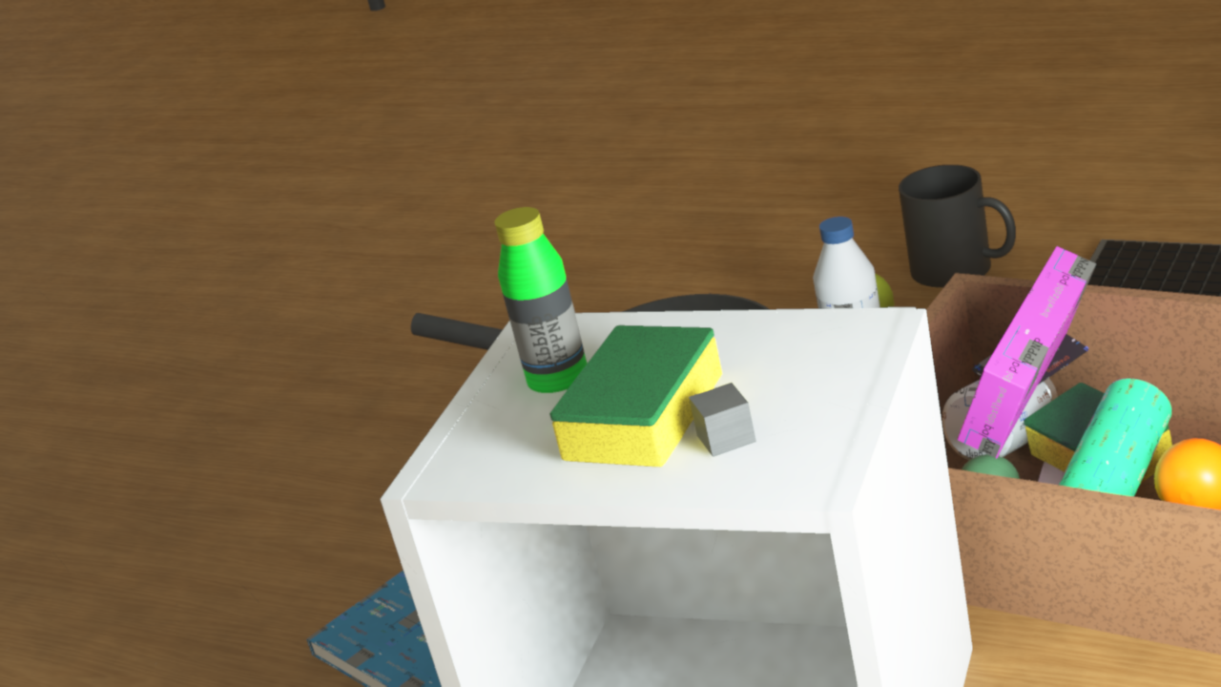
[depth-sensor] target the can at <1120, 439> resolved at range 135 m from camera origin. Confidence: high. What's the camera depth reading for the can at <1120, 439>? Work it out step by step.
135 m can't be right, so I'll go by the picture.
Real span ≈ 5.1 cm
Endpoints: (1089, 426), (1150, 457)
Apparent span = sqrt((1150 - 1089)^2 + (457 - 426)^2) = 68 px
Focal length ≈ 1760 px
Distance from the camera = focal length * real span / apparent span = 1760 * 5.1 / 68 = 132.0 cm
